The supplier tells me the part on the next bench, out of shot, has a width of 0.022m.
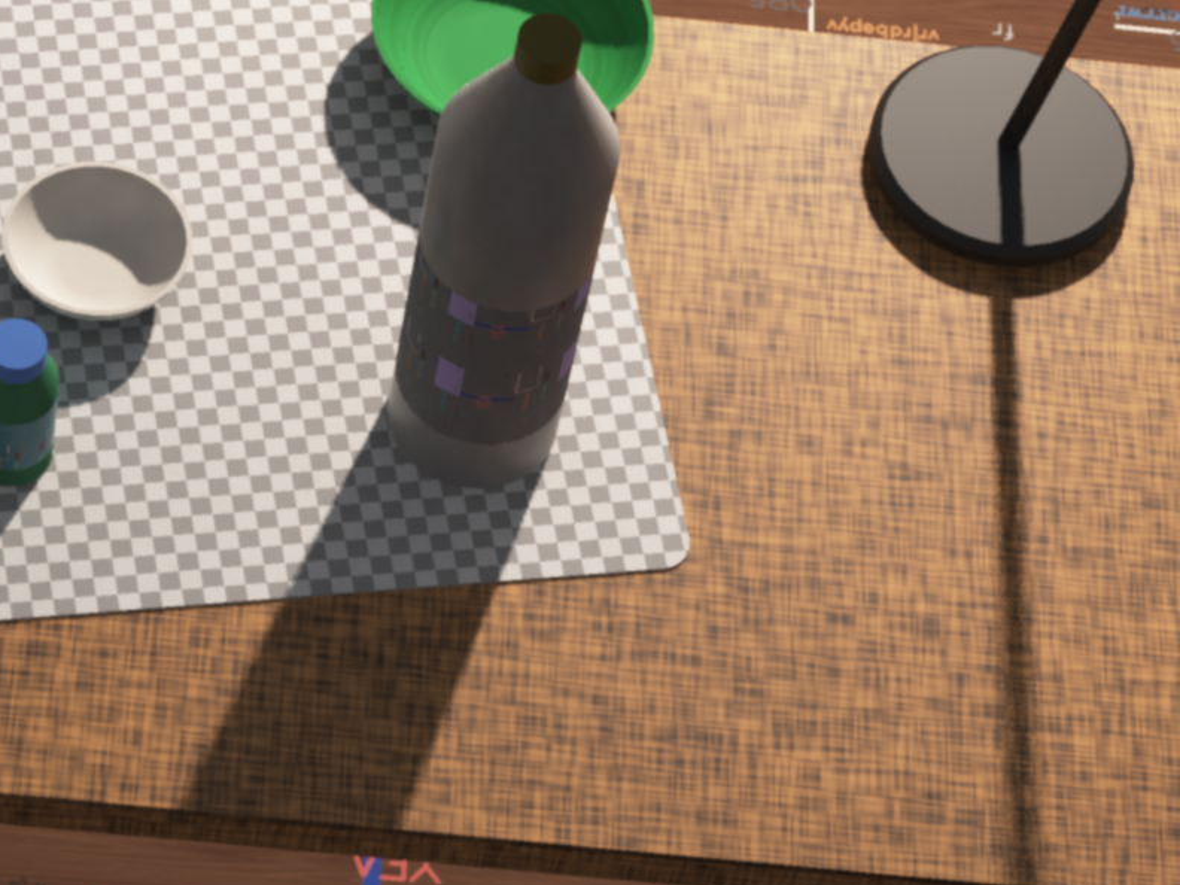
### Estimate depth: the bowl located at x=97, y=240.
2.6m

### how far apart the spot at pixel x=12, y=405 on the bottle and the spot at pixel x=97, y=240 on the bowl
0.17m

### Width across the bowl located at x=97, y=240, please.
0.1m

